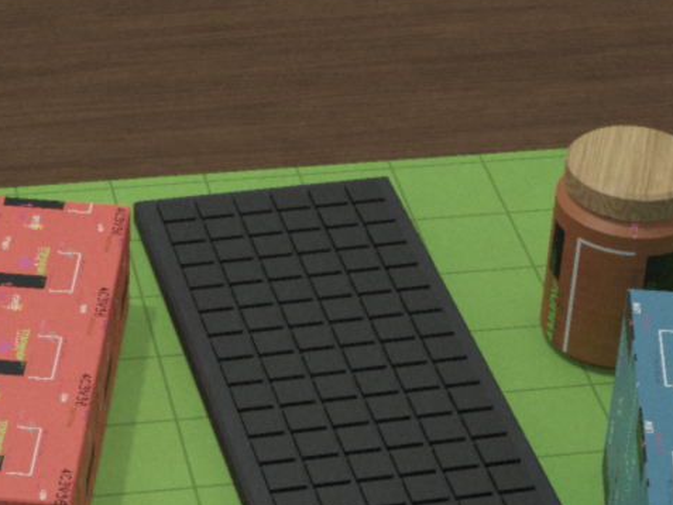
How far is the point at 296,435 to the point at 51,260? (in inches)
That's roughly 5.4 inches.
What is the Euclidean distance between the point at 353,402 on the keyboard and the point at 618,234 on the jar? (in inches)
5.5 inches
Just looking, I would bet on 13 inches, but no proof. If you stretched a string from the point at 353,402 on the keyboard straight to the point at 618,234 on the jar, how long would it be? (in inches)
5.5 inches or so.
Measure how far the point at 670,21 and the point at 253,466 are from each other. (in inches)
87.1 inches or so.
